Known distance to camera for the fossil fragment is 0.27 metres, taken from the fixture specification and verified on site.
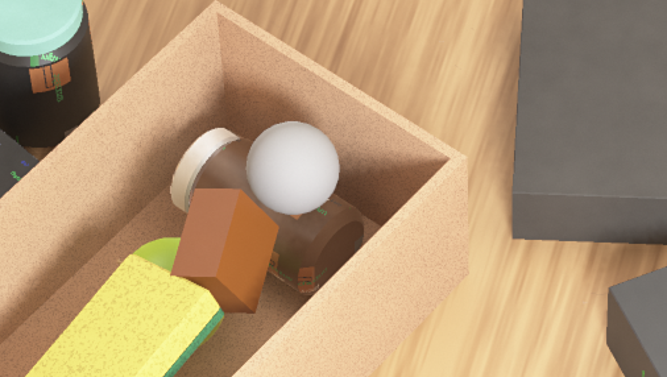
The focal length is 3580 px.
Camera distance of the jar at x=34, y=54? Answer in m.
2.24 metres
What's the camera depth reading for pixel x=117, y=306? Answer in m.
2.12 metres
